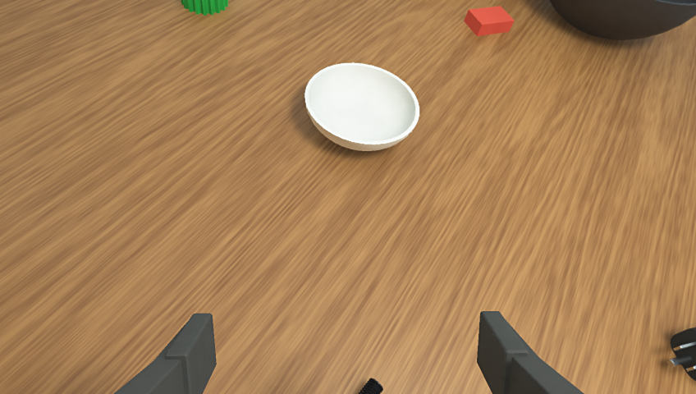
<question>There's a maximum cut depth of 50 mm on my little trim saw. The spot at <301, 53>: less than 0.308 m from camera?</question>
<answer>no</answer>
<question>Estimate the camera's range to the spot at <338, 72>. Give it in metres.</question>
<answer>0.376</answer>
